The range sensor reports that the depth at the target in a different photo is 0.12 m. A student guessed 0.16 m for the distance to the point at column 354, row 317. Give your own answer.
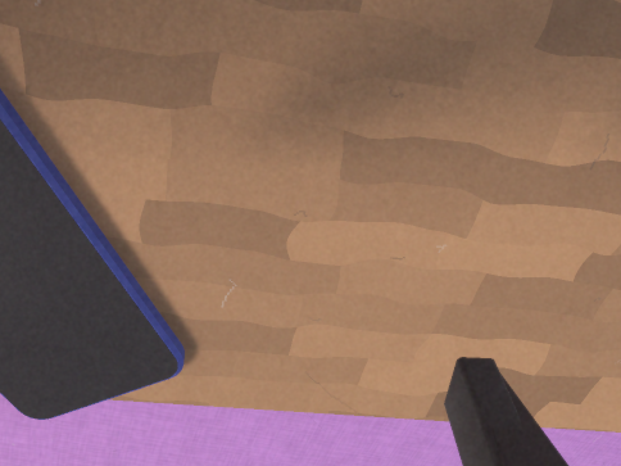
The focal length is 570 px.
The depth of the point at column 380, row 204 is 0.19 m.
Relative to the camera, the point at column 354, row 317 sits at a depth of 0.22 m.
